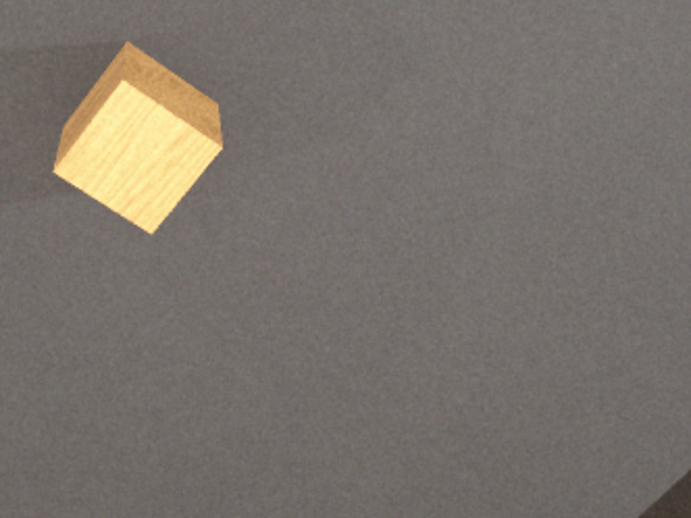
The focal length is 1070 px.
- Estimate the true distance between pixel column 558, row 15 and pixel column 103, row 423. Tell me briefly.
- 10.8 inches
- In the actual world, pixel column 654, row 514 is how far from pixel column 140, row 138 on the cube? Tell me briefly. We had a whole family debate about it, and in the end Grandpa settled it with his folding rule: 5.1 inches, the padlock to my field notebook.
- I'd say 22.4 inches.
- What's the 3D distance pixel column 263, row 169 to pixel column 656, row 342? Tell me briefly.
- 8.2 inches or so.
